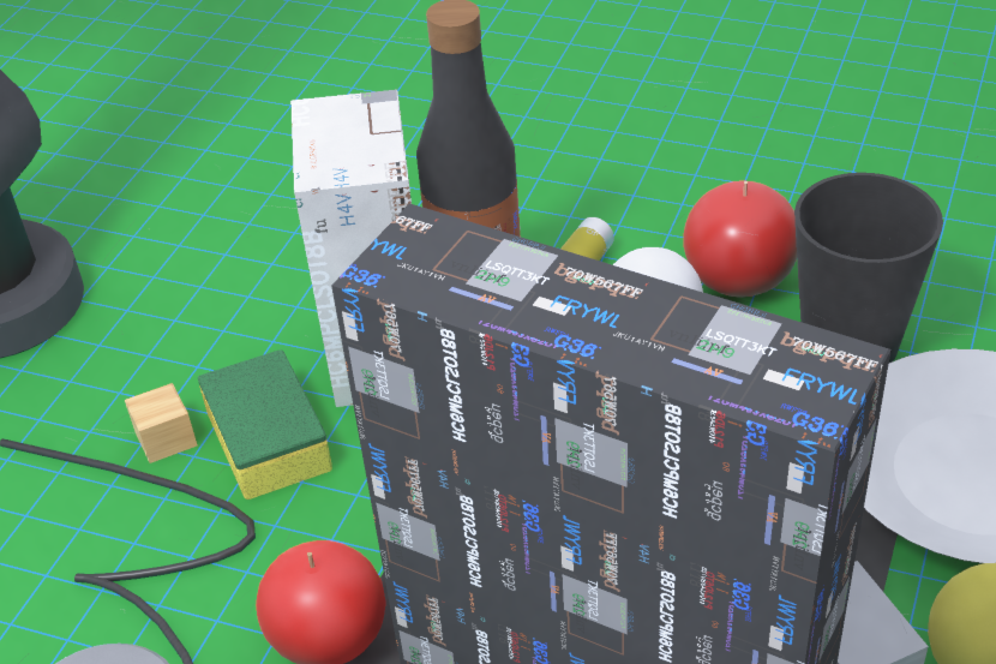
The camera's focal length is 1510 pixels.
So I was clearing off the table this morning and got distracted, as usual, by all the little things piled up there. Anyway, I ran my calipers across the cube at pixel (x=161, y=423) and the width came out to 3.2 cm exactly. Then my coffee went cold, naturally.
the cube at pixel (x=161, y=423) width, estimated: 3.2 cm
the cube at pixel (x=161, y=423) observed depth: 92.1 cm
